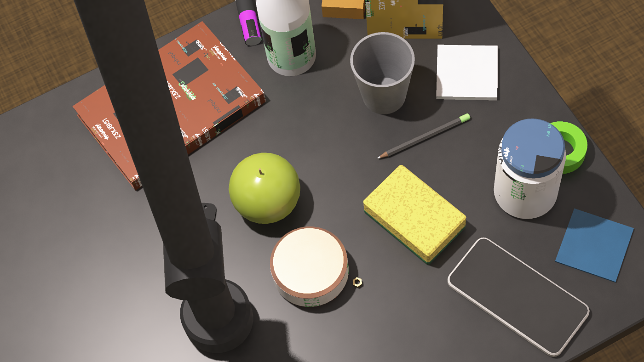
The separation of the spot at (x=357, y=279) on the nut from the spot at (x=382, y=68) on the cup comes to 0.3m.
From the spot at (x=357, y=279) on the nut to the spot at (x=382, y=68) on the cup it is 0.3m.
